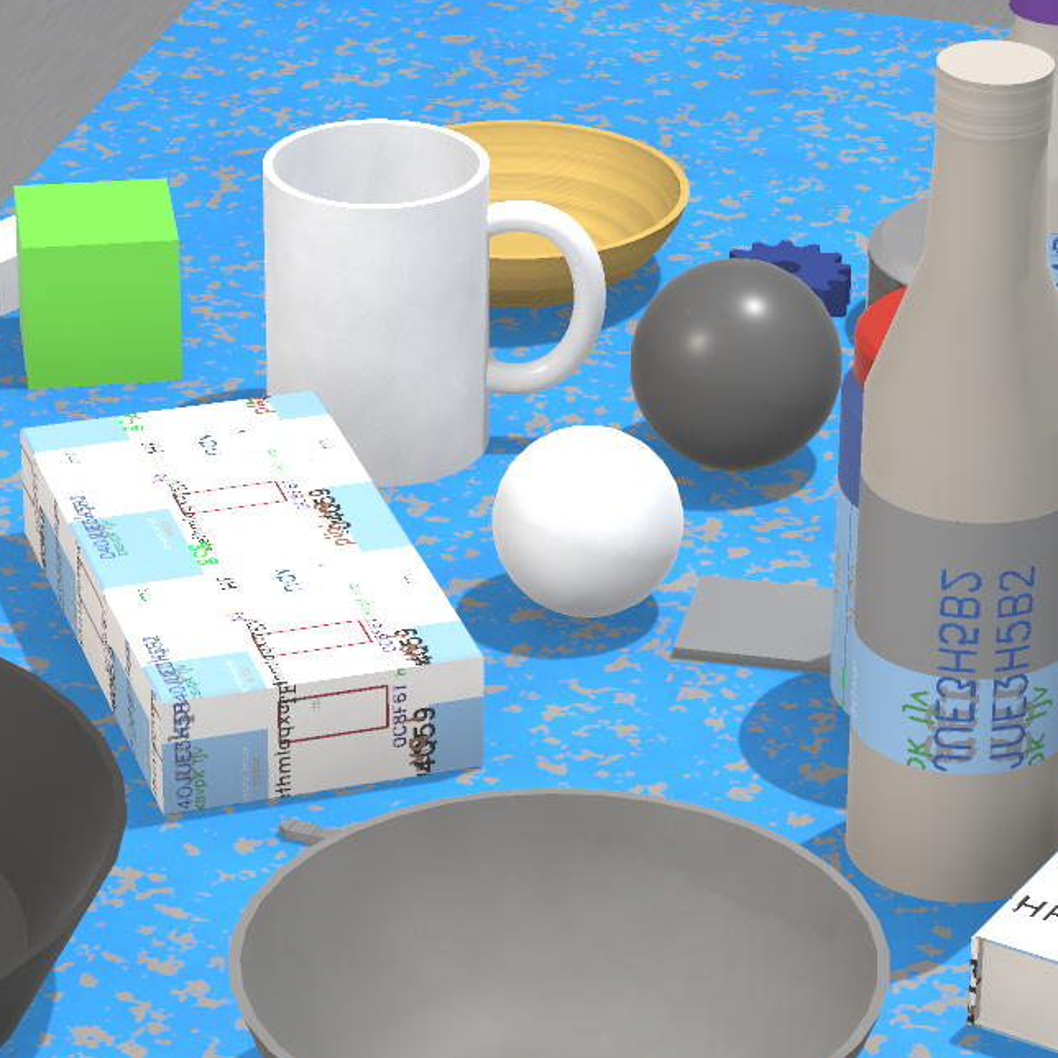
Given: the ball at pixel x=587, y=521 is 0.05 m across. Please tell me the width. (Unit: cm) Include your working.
Actual size = 5.0 cm, as given
No estimate is needed, so the answer is 5.0 cm.
